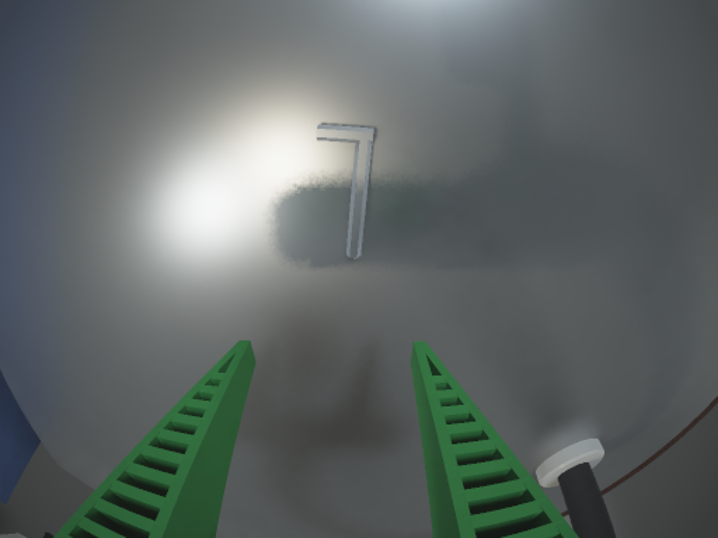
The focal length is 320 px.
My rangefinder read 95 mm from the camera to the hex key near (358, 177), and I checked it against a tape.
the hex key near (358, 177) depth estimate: 95 mm.
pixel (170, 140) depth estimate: 92 mm.
